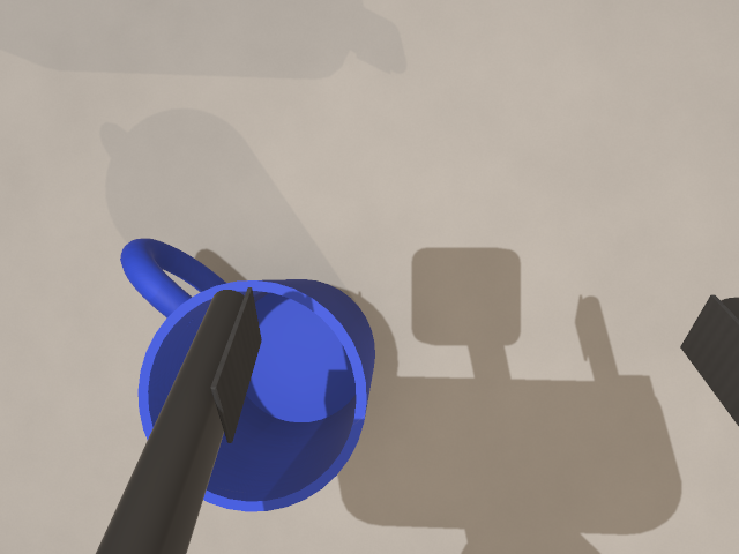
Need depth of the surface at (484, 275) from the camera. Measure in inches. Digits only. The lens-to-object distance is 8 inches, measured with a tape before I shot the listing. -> 8
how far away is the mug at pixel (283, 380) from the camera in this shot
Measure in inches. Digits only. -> 8
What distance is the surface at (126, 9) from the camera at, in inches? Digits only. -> 8.3
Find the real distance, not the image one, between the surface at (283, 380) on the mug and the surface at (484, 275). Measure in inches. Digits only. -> 4
